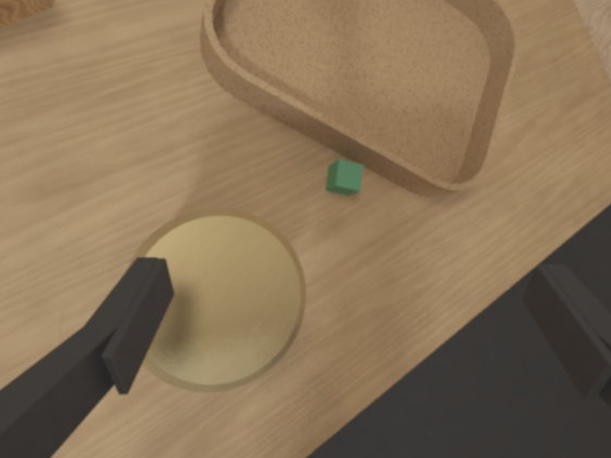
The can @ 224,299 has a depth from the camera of 0.156 meters.
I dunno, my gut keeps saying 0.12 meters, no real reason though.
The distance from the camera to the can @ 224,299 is 0.156 meters.
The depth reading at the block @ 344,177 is 0.279 meters.
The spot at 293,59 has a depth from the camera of 0.294 meters.
